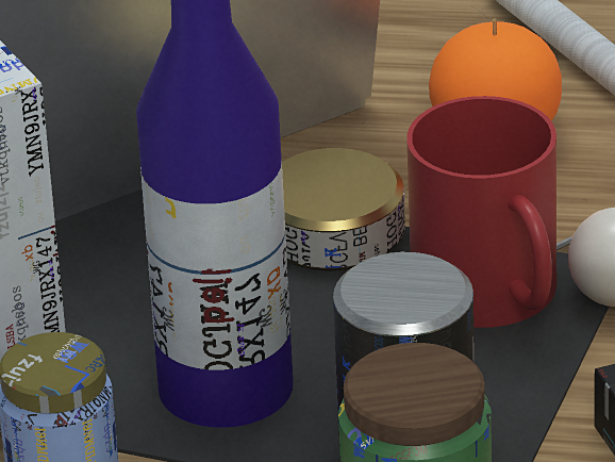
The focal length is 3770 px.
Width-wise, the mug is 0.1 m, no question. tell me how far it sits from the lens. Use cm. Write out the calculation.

True size ≈ 10.0 cm, as given
Opposite edges: (409, 211), (555, 211)
Apparent size = 555 − 409 = 146 px
Distance from the camera = focal length × true size ÷ apparent size = 3770 × 10.0 ÷ 146 = 258.2 cm
